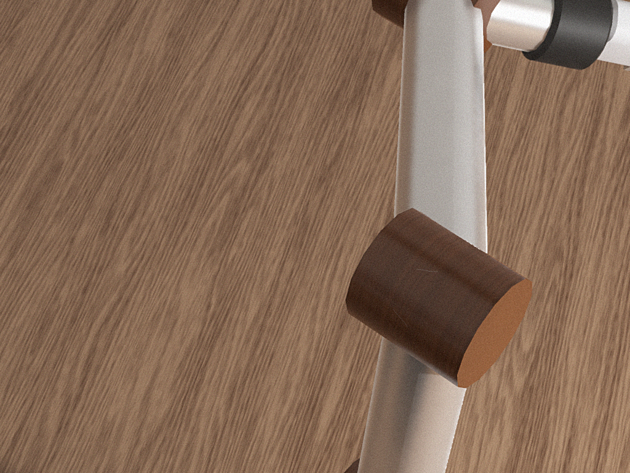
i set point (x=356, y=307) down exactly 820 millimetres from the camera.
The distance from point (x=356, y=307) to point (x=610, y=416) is 512 millimetres.
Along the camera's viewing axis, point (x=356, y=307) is 820 millimetres out.
